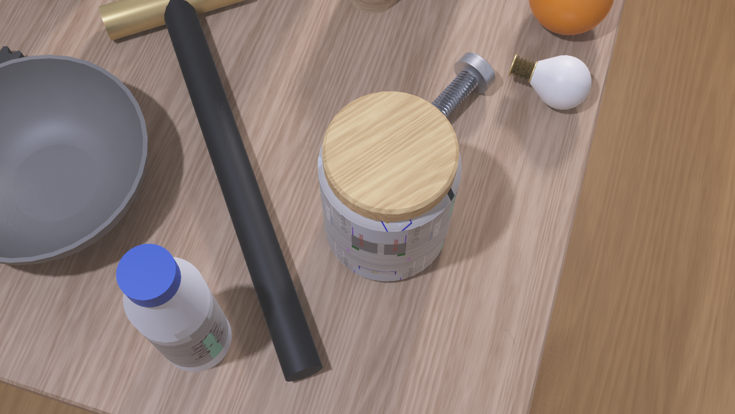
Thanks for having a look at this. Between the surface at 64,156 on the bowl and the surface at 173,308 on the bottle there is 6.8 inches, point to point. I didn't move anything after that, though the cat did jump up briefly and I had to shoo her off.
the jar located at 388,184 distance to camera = 14.5 inches.
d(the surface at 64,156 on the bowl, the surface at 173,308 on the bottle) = 6.8 inches.
